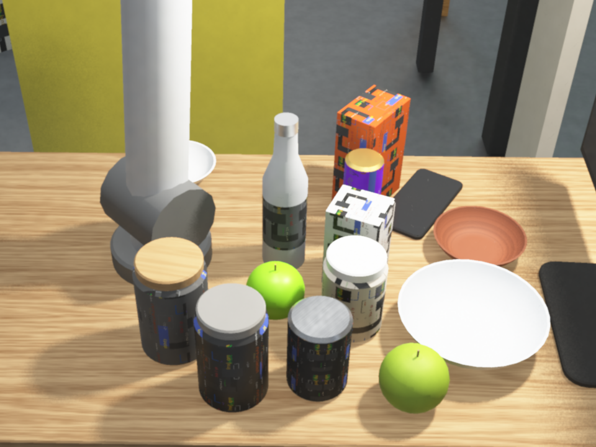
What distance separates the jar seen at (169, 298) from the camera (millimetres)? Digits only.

971

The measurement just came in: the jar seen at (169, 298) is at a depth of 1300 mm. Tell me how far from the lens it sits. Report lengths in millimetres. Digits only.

1300

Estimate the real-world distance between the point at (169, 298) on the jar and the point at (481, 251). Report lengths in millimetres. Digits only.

644

